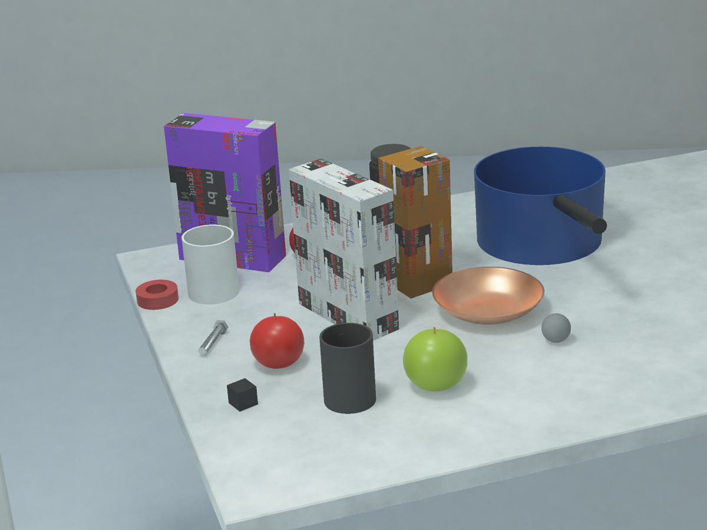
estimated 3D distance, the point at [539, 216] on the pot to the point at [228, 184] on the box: 0.47 m
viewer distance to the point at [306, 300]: 2.05 m
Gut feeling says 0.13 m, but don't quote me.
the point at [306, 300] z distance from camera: 2.05 m
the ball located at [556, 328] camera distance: 1.91 m
